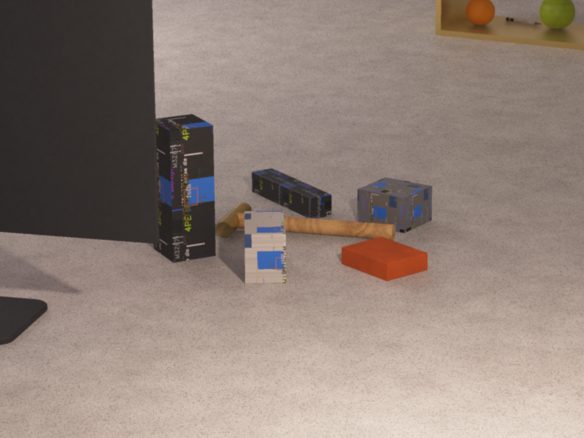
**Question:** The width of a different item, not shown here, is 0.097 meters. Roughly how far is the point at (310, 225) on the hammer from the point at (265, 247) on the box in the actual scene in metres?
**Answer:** roughly 0.25 meters

